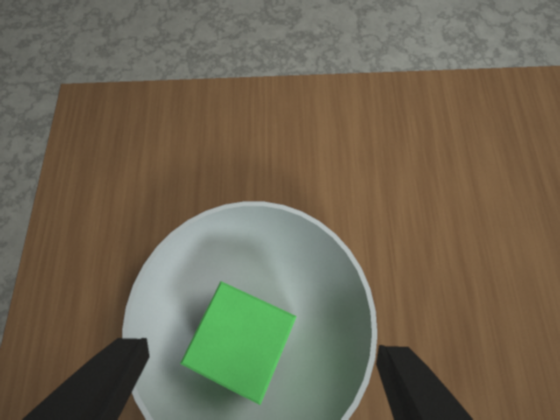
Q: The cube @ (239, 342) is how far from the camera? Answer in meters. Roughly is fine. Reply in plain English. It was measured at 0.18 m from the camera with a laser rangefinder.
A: The range from the camera to the cube @ (239, 342) is 0.18 m.
